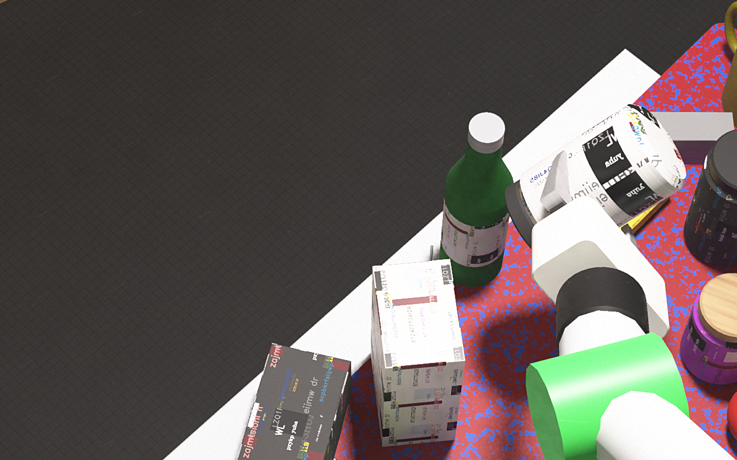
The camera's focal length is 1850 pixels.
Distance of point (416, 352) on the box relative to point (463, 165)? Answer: 0.18 m
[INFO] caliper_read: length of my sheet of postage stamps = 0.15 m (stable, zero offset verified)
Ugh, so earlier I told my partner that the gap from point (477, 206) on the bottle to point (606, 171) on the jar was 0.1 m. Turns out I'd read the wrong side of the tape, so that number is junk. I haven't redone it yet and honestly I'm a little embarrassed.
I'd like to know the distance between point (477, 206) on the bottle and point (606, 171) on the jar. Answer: 0.17 m
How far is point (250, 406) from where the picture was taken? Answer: 1.67 m
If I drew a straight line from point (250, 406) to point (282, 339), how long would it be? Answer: 1.05 m
